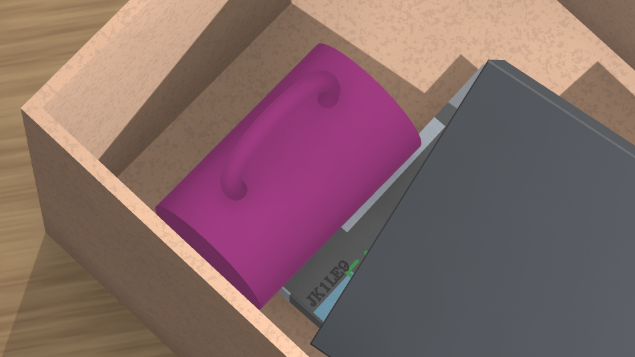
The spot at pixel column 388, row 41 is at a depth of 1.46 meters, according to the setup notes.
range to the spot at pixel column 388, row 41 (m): 1.46
